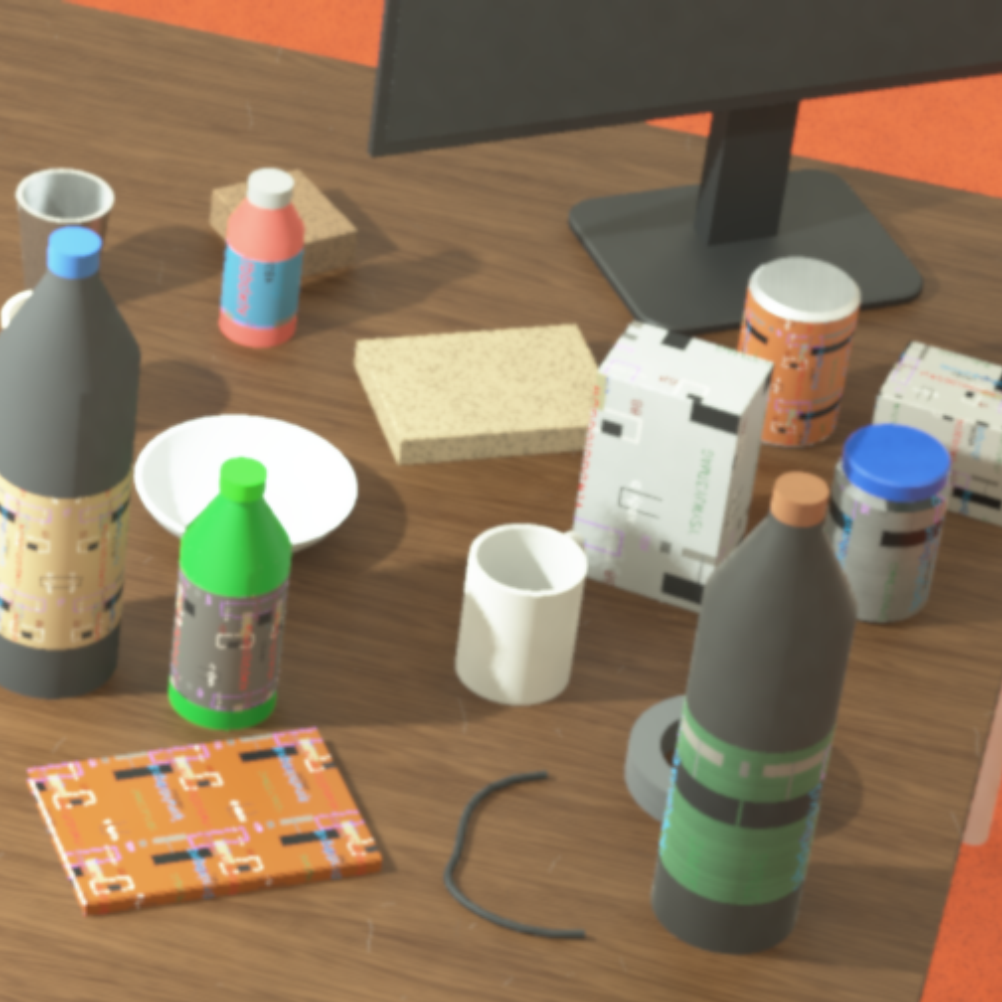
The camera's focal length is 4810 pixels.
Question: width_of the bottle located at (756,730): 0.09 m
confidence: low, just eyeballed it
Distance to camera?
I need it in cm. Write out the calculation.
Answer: Actual size ≈ 8.7 cm
Opposite edges: (684, 697), (834, 727)
Size in the image = √((834 − 684)² + (727 − 697)²) = 153 px
Depth = focal length × actual size ÷ size in the image = 4810 × 8.7 ÷ 153 = 273.5 cm
